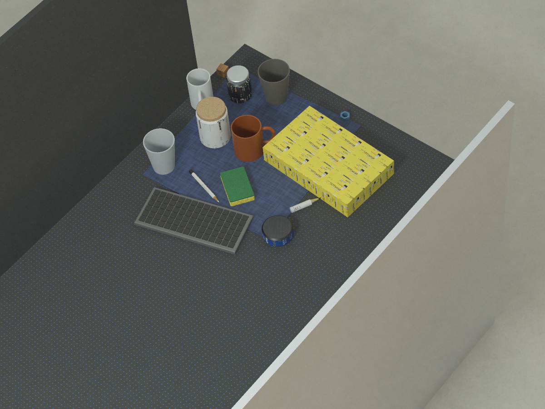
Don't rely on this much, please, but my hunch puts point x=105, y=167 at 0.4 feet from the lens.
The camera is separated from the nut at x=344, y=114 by 13.9 feet.
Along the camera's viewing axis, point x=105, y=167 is 15.1 feet out.
